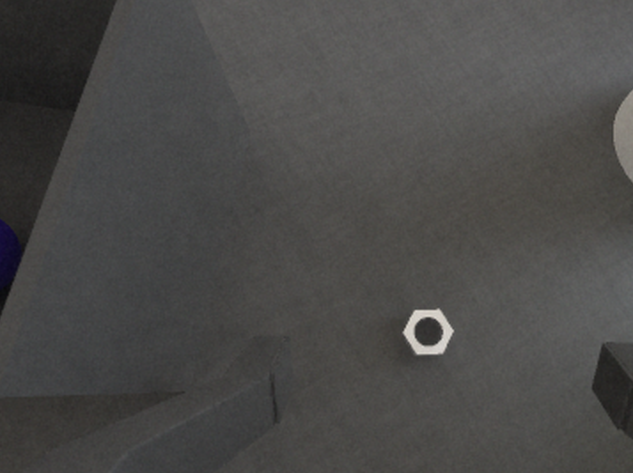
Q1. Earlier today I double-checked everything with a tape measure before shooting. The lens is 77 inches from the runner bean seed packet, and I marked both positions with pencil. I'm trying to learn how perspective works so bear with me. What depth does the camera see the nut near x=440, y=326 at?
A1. Roughly 4.8 inches.

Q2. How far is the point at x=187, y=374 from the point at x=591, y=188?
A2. About 5.5 inches, straight-line.

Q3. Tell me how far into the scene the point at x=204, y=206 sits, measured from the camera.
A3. Around 5 inches.

